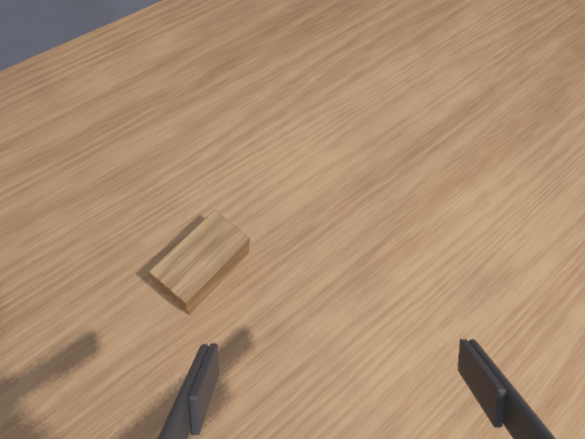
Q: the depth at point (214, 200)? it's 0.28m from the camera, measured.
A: 0.28m
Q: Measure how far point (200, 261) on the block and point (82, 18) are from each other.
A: Approximately 1.263m
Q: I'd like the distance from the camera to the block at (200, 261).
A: Approximately 0.239m
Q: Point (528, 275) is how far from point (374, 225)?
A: Approximately 0.099m
